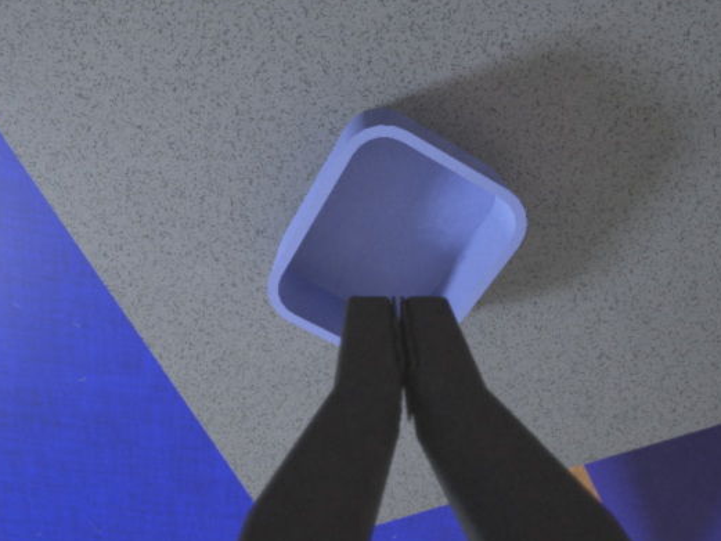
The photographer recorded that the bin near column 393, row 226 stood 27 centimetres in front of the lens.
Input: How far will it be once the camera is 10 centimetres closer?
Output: 17 centimetres.
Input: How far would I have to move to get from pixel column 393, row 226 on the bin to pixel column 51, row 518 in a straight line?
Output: 29.5 centimetres.
